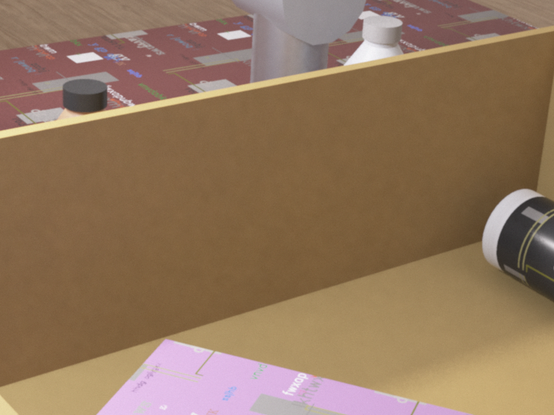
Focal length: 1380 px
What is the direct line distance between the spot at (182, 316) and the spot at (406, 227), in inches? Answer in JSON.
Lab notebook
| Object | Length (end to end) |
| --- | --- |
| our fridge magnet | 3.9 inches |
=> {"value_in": 7.8}
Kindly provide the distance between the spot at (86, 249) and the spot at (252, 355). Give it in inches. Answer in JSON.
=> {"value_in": 5.3}
